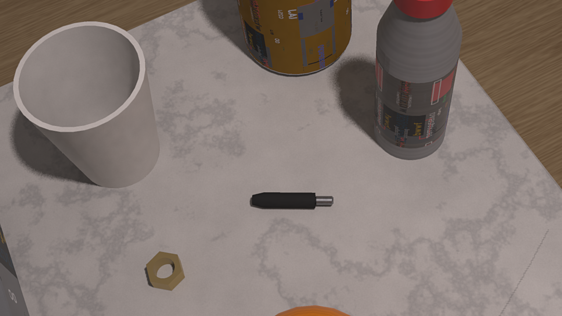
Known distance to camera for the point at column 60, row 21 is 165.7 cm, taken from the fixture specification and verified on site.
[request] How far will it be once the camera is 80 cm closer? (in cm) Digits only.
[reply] 85.7
